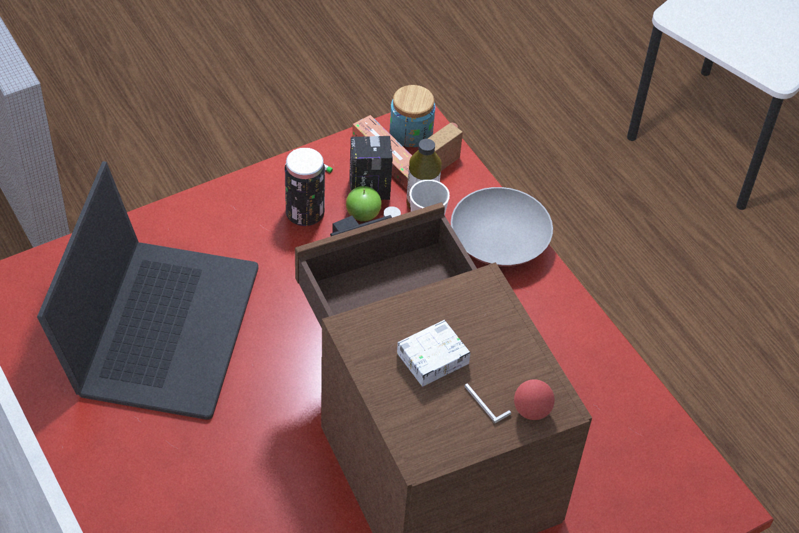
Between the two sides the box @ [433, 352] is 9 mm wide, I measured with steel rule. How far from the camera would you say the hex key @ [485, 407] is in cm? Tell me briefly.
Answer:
About 215 centimeters.
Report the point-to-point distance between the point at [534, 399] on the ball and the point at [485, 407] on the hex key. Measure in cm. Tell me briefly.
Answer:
I'd say 8 centimeters.
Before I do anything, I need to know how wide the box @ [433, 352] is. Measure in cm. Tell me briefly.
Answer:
About 9 centimeters, going by the photo. Is 9 mm a typo?
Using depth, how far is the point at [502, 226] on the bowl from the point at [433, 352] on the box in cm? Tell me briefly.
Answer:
It comes to 65 centimeters.
